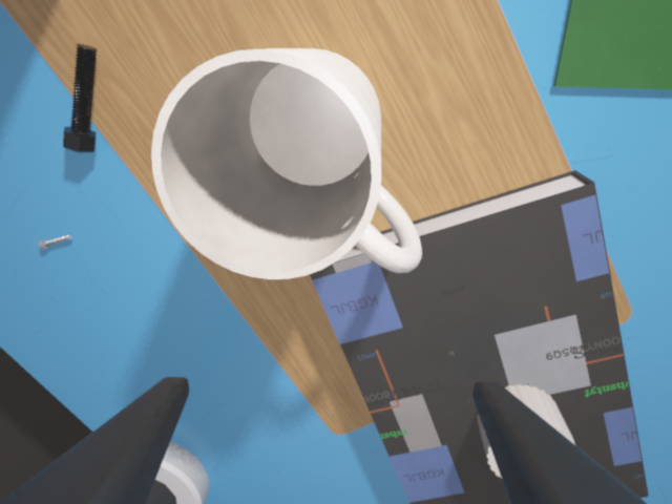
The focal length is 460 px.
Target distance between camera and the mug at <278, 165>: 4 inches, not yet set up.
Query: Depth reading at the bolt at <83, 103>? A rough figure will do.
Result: 10 inches
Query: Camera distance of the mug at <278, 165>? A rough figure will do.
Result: 10 inches
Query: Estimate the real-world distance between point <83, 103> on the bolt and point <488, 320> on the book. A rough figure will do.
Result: 10 inches
